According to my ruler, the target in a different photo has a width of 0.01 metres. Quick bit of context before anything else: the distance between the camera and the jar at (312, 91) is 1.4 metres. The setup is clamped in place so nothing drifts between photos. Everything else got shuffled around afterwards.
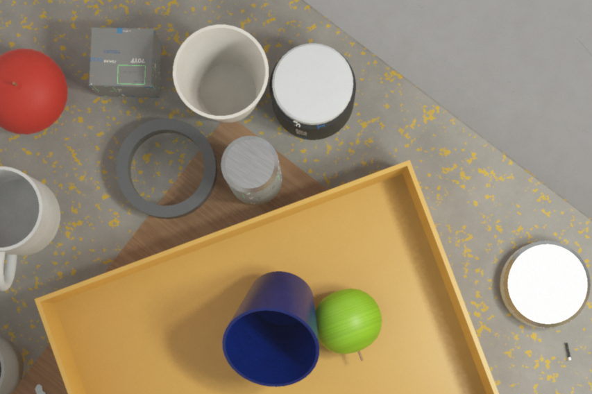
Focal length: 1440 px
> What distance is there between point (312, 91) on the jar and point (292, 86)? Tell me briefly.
Straight line: 0.02 metres.
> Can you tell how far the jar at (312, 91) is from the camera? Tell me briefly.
According to the information above, 1.4 metres.
